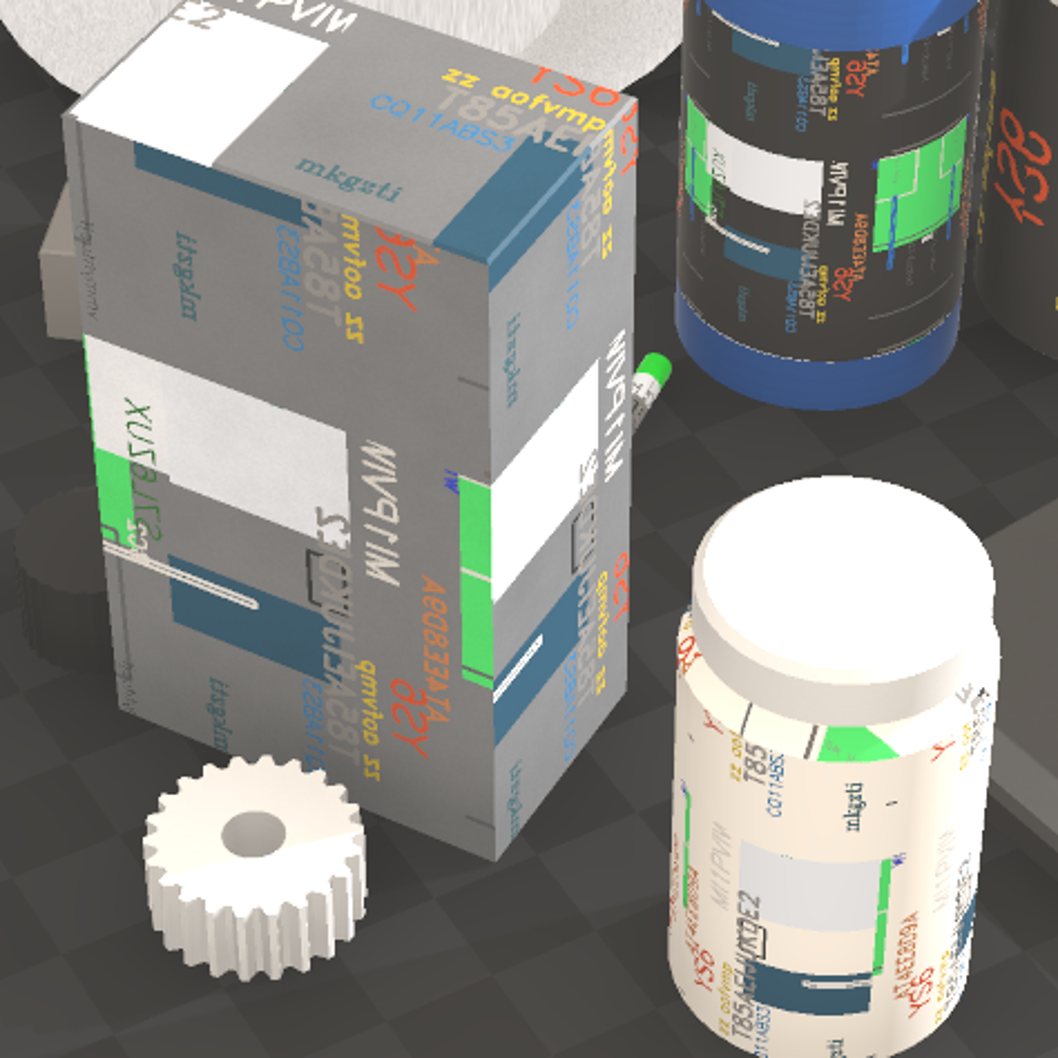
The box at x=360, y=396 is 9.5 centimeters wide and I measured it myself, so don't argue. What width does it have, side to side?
9.5 centimeters wide.
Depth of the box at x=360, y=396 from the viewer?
The depth is 70 centimeters.
